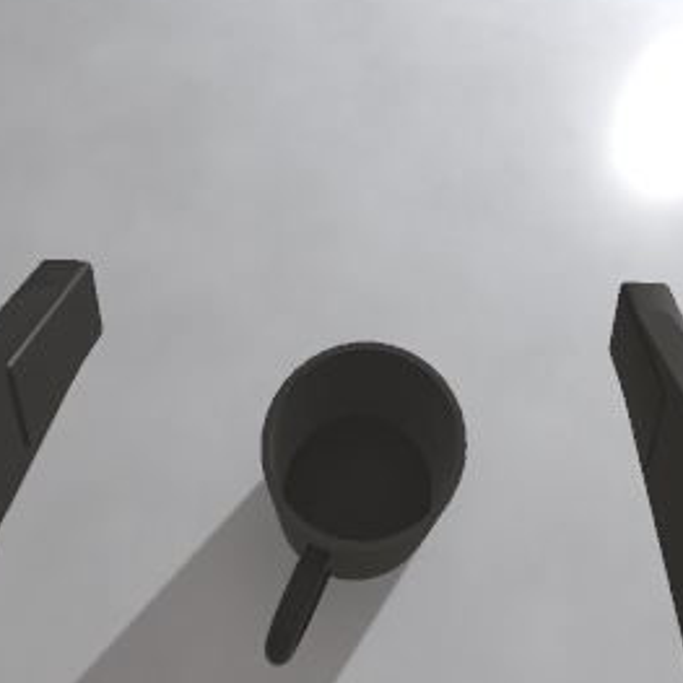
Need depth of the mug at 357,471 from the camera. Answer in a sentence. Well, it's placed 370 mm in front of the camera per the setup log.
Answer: The distance from the camera to the mug at 357,471 is 370 mm.
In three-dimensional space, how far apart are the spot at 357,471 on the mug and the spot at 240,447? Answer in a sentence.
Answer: In the real scene, the spot at 357,471 on the mug and the spot at 240,447 are separated by 55 mm, point to point.
